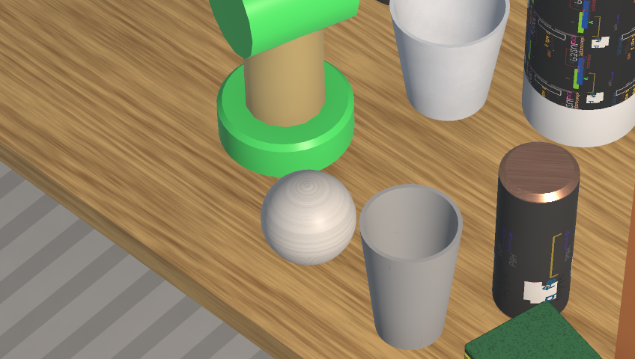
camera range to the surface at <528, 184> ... 5.3 feet
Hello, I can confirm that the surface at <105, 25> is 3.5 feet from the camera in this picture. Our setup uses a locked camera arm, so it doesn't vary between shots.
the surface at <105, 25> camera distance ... 3.5 feet
